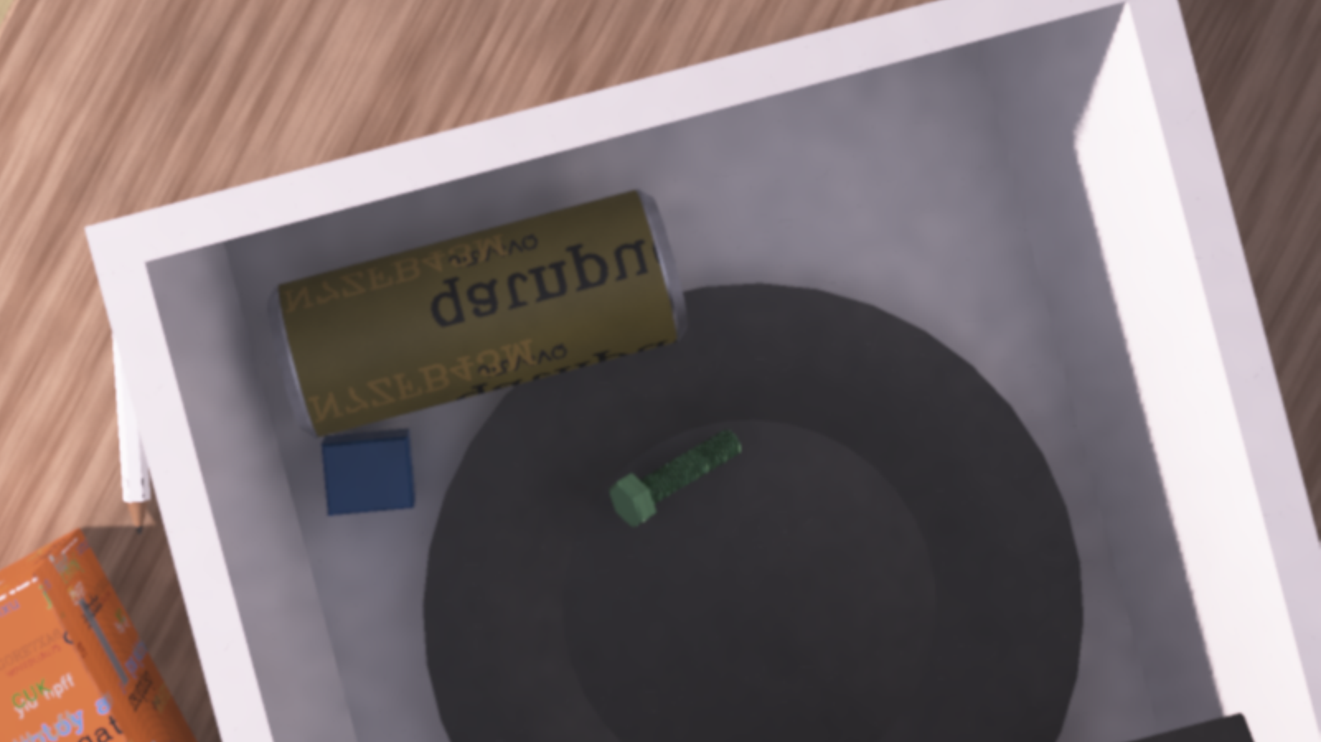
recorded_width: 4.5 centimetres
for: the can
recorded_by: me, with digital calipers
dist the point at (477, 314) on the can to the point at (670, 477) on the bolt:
8.6 centimetres
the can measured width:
4.5 centimetres
